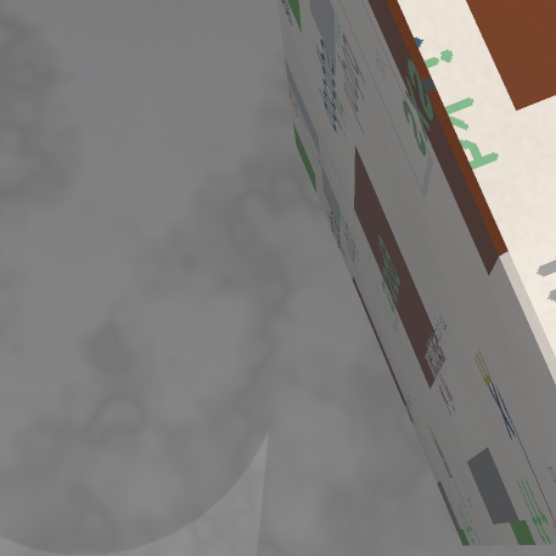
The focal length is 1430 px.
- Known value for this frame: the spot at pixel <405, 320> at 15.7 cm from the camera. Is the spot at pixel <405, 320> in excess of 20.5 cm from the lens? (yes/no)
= no
